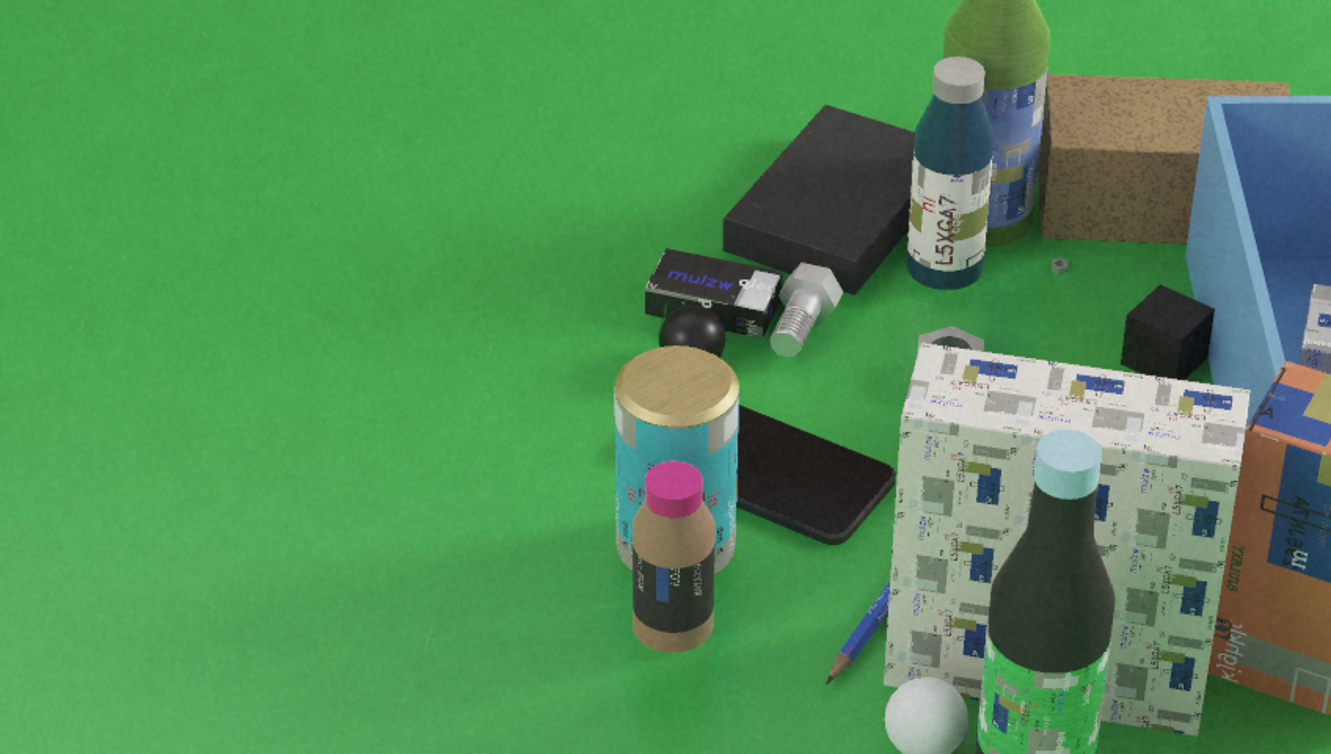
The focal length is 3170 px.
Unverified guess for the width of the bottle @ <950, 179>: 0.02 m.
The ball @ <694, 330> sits 1.85 m from the camera.
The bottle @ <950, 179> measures 0.05 m across.
